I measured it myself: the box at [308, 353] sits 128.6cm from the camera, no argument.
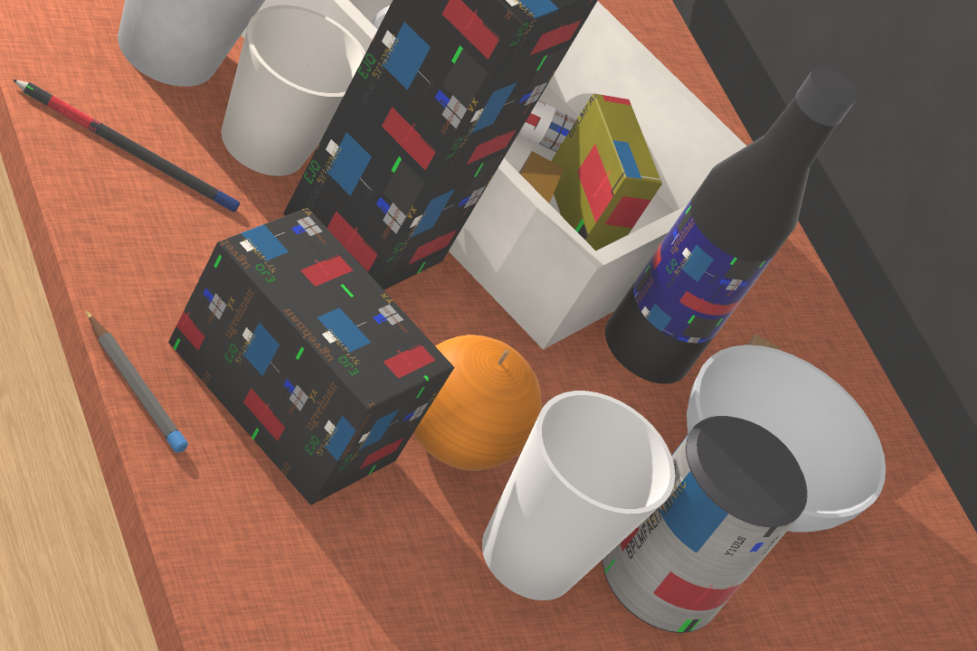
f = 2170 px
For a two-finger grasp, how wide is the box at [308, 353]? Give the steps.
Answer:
Depth = 128.6 cm (given)
Endpoints: (233, 416), (379, 287)
Apparent span = √((379 − 233)² + (416 − 287)²) = 195 px
Physical span = depth × apparent span ÷ focal length = 128.6 × 195 ÷ 2170 = 11.6 cm
